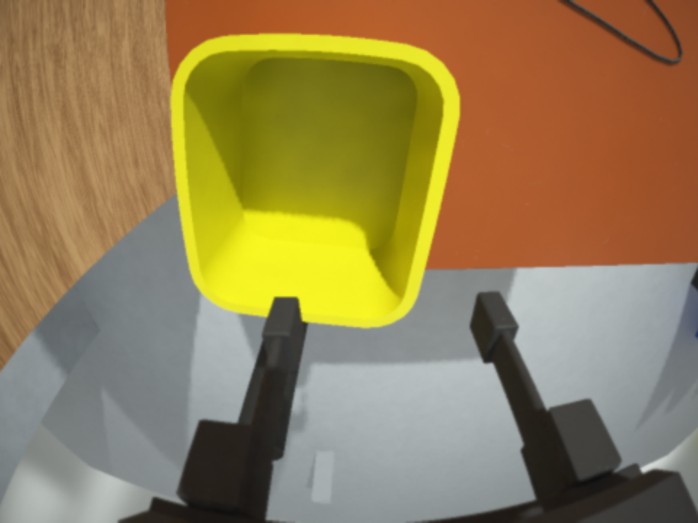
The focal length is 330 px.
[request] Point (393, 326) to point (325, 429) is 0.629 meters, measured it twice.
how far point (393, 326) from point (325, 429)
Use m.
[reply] 0.629
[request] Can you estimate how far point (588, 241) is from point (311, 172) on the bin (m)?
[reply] 0.198
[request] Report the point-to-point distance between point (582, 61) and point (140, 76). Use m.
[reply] 0.439
